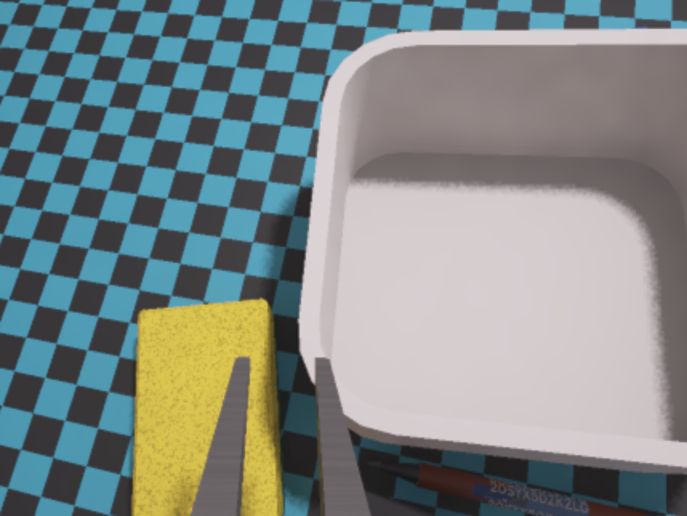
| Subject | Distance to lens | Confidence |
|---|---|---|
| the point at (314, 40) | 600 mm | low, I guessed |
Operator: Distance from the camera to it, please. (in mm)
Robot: 316 mm
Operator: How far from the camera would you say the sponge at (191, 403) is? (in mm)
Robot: 220 mm
